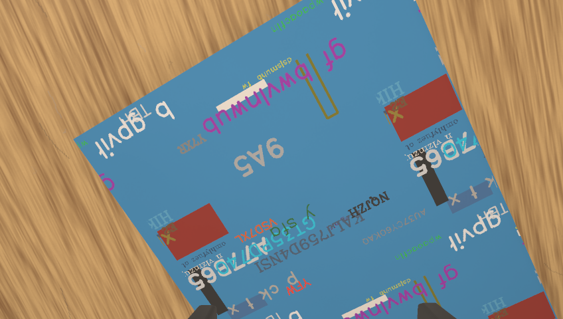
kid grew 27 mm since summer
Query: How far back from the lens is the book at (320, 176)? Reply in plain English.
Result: Approximately 152 mm.
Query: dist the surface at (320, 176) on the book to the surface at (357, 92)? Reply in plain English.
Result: Straight line: 38 mm.
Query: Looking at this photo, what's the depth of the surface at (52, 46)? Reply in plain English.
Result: It's roughly 152 mm from the lens.
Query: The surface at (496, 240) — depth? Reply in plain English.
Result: Looks like 158 mm.
